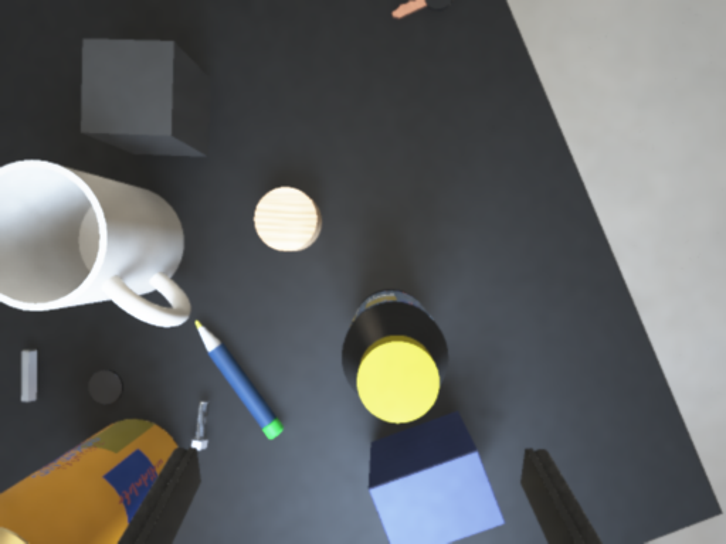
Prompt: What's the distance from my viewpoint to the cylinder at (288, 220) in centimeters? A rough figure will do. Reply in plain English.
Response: I'd estimate 26 cm.

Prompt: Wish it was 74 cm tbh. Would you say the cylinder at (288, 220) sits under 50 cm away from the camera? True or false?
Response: true

